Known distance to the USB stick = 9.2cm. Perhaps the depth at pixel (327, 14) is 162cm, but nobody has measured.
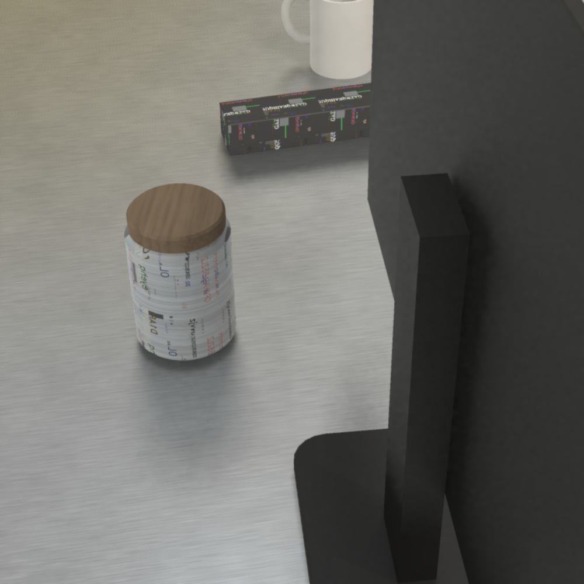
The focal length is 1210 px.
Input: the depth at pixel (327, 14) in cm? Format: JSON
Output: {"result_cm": 124.6}
